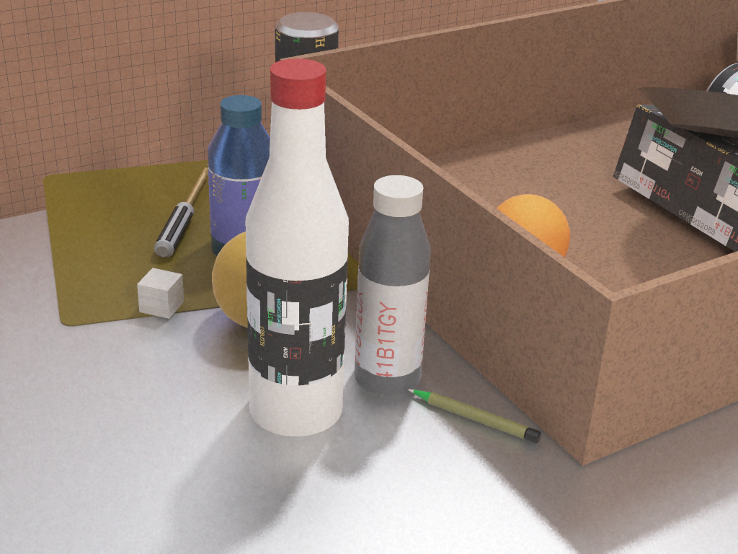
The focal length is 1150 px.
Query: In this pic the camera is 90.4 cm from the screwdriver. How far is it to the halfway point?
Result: 45.2 cm
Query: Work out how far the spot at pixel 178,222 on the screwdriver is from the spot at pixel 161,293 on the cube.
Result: 10.9 cm
